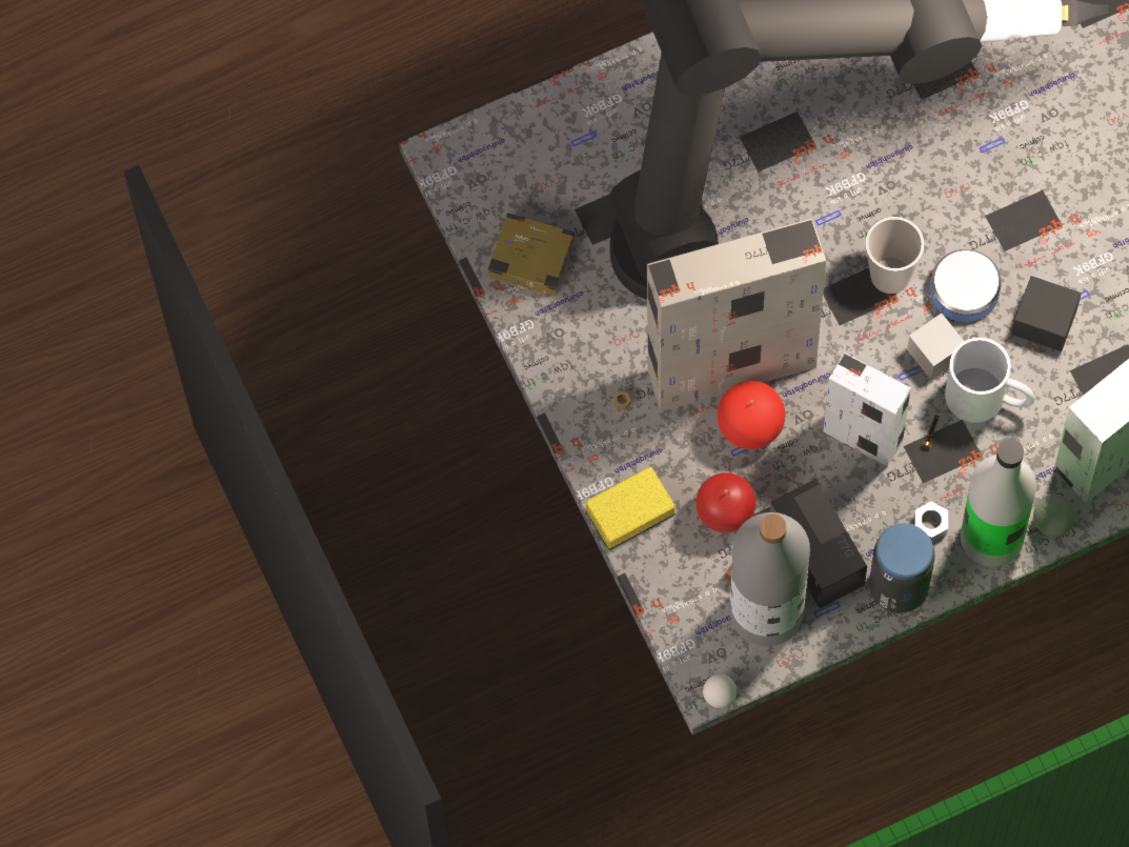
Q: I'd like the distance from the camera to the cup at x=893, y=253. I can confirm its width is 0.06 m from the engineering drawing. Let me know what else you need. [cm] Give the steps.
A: Physical span ~ 6.0 cm (from the question)
Edges: (867, 255), (921, 255)
Span in the image = 921 - 867 = 54 px
Focal length ~ 4530 px
Distance from the camera = focal length * physical span / span in the image = 4530 * 6.0 / 54 = 503.3 cm
